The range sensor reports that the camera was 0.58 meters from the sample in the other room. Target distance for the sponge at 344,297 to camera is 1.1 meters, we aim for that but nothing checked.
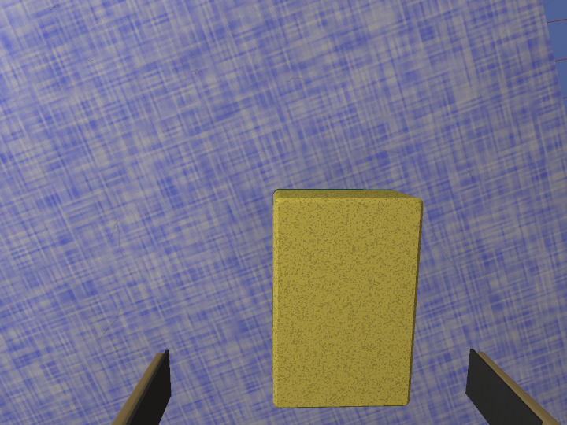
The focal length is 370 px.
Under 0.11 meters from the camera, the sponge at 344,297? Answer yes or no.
no
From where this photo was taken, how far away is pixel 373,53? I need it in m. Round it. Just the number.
0.19
